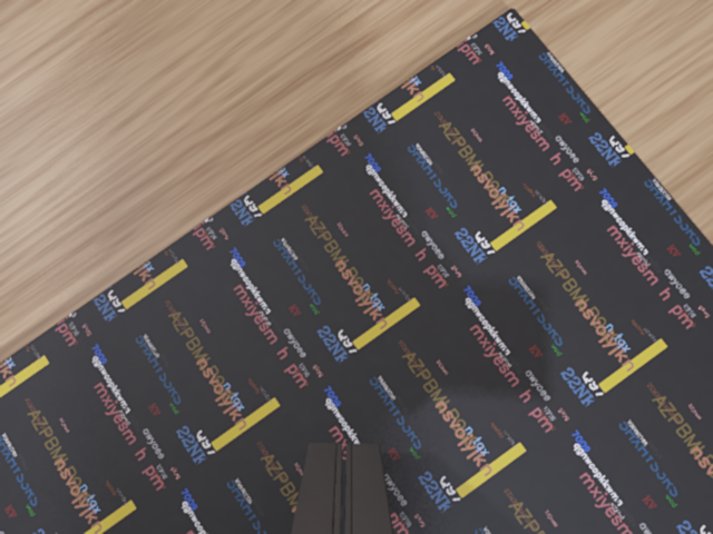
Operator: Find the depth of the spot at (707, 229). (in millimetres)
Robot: About 157 millimetres
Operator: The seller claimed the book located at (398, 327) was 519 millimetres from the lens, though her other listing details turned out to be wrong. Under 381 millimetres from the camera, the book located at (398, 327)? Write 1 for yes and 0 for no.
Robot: 1
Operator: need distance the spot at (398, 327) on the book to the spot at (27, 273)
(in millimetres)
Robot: About 125 millimetres
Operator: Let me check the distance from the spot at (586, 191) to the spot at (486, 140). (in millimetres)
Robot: About 34 millimetres
